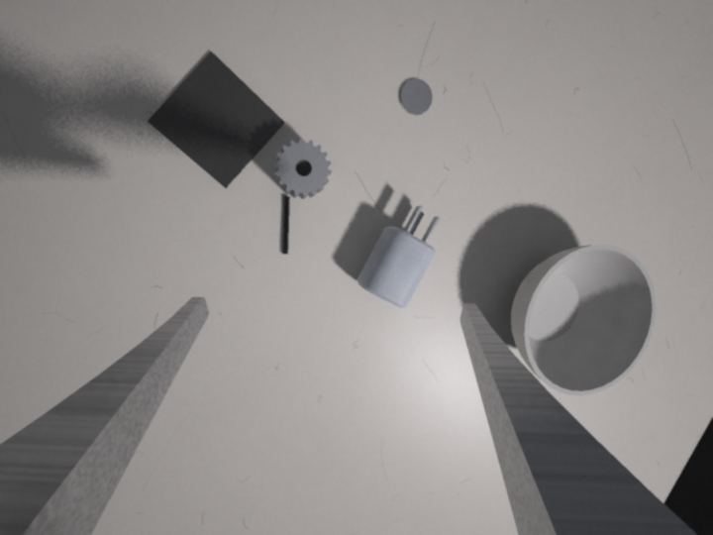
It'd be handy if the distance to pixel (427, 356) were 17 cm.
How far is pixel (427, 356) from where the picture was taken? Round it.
Approximately 24 cm
